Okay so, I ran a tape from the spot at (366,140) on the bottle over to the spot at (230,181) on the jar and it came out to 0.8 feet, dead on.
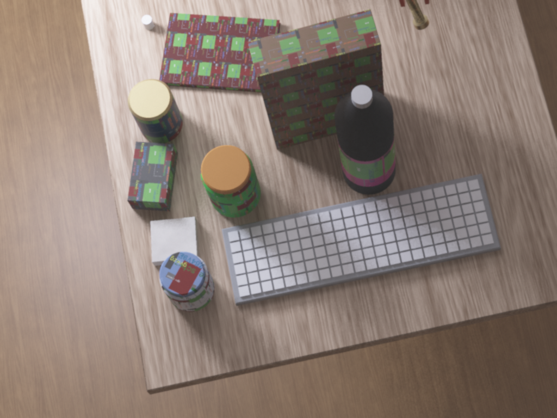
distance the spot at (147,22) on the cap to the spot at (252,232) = 1.4 feet
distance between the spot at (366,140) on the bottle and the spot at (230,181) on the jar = 0.8 feet
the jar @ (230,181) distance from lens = 7 feet
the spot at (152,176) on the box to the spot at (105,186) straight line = 2.8 feet
